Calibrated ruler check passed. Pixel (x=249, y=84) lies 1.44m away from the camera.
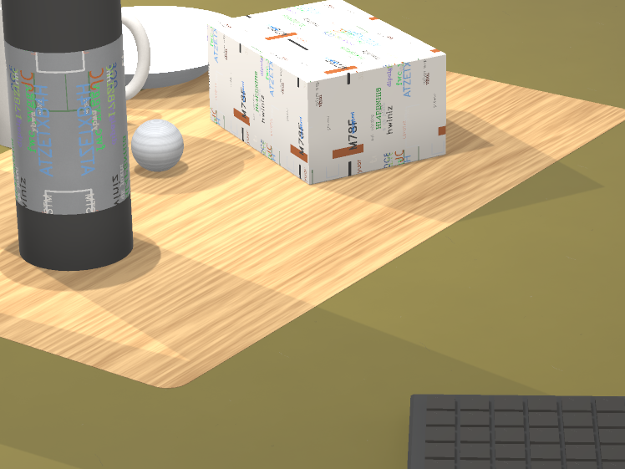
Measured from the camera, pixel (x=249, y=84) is 1.44m away.
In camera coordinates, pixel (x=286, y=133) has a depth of 1.41m.
